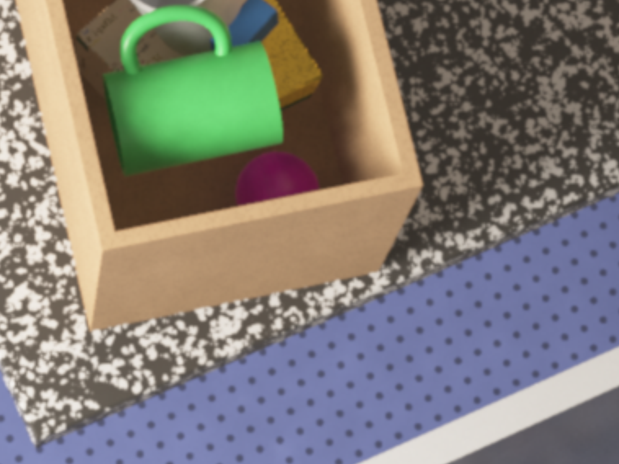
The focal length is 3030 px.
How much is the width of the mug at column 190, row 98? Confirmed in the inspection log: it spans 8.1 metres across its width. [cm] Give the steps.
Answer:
8.1 metres can't be right, so I'll go by the picture.
Distance from the camera ~ 187.2 cm
Opposite edges: (107, 99), (268, 65)
Span in the image = sqrt((268 - 107)**2 + (99 - 65)**2) = 165 px
Real span = distance from the camera * span in the image / focal length = 187.2 * 165 / 3030 = 10.2 cm
